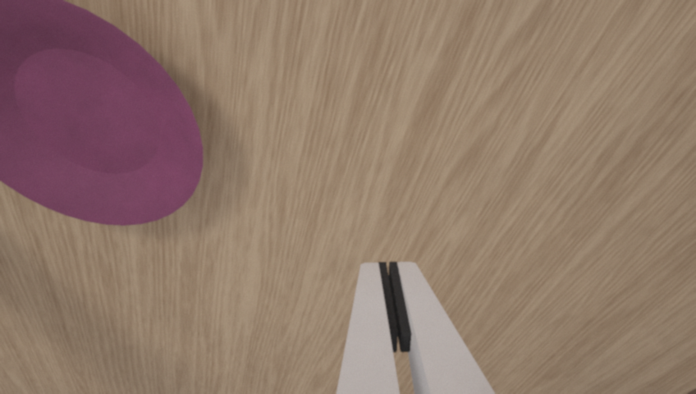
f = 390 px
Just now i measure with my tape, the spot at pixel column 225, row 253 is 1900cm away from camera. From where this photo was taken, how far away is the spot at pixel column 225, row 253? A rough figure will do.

Roughly 35cm. The 1900cm figure must have the wrong number or unit.

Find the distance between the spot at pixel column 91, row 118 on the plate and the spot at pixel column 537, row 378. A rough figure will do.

53cm

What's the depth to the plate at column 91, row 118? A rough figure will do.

26cm

